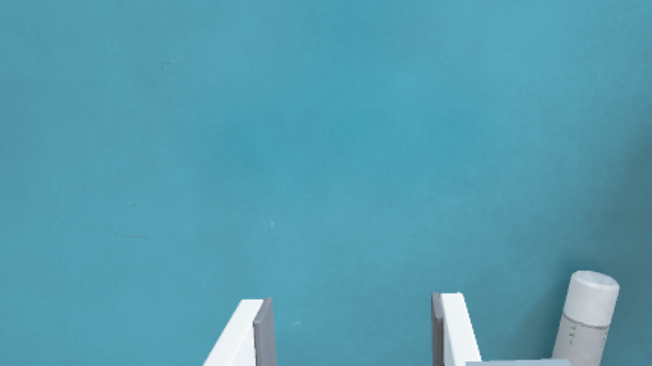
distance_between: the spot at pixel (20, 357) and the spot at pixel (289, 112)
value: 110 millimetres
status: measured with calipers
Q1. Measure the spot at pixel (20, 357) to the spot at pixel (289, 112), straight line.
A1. 110 millimetres

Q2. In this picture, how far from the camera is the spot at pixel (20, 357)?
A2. 230 millimetres

